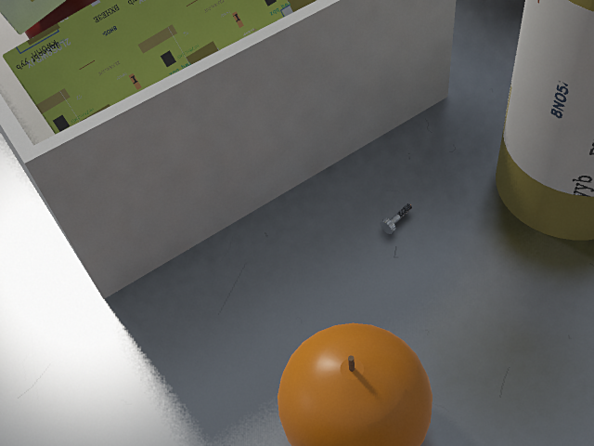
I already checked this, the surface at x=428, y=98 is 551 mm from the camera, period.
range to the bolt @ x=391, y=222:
489 mm
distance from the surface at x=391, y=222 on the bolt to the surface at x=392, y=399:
156 mm
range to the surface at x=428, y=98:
551 mm
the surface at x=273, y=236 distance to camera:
503 mm
